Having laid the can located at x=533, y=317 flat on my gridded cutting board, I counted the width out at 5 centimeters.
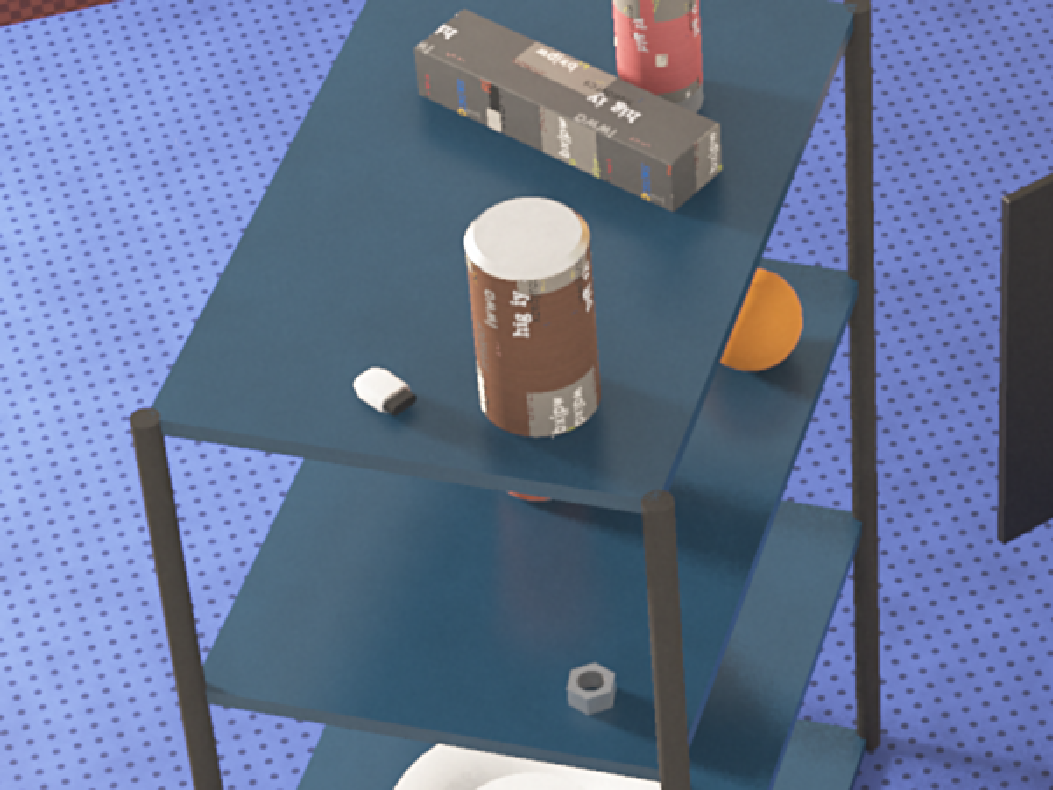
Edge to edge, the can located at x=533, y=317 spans 5 centimeters.
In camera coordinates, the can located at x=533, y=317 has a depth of 178 centimeters.
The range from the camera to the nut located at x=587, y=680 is 195 centimeters.
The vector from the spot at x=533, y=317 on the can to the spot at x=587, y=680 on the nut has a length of 23 centimeters.
